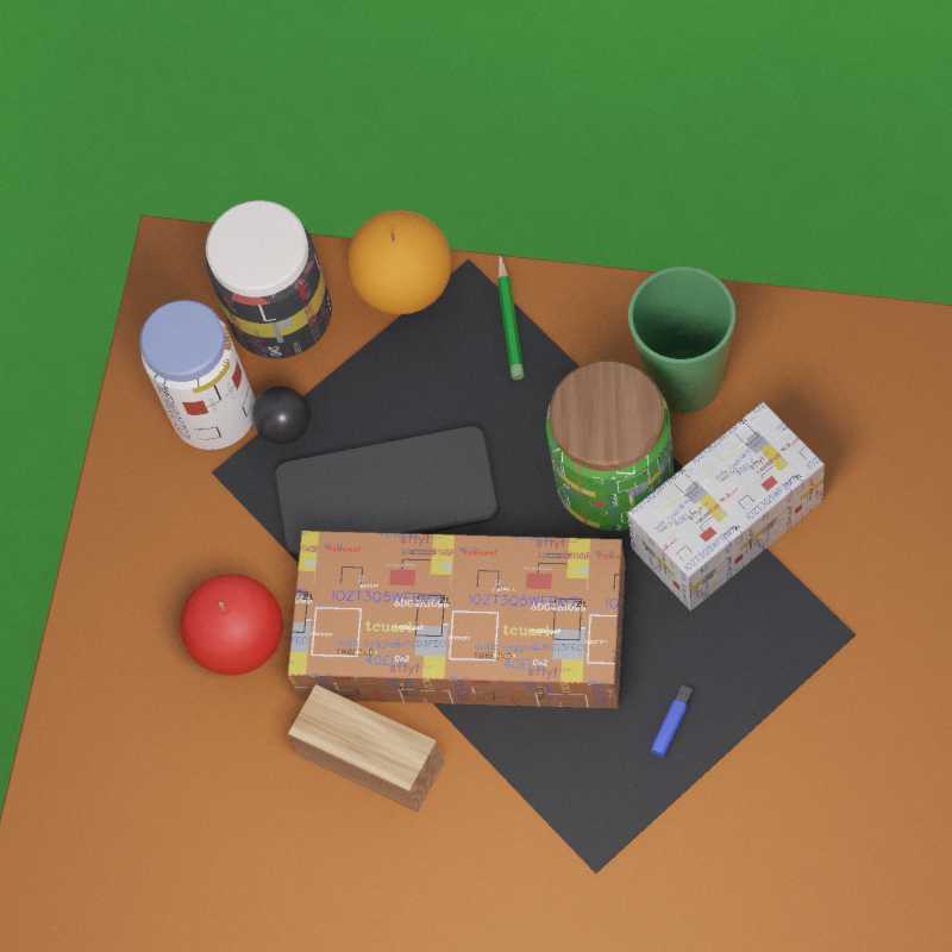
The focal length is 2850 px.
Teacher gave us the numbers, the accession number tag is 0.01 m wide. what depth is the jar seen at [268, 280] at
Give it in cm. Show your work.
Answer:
Physical span ≈ 7.5 cm
Endpoints: (218, 296), (318, 263)
Span in the image = √((318 - 218)² + (296 - 263)²) = 105 px
Distance = focal length · physical span / span in the image = 2850 · 7.5 / 105 = 203.6 cm
